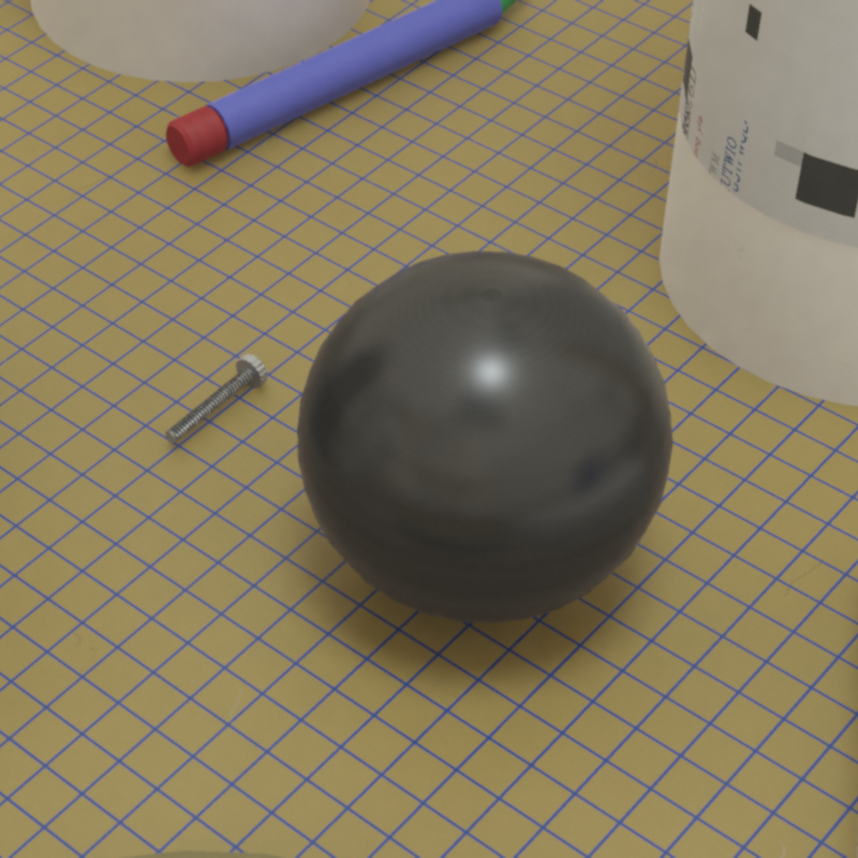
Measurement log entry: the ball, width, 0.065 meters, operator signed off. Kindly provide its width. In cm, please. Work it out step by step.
Real size ≈ 6.5 cm, as given
There's nothing to calculate: the width is 6.5 cm.
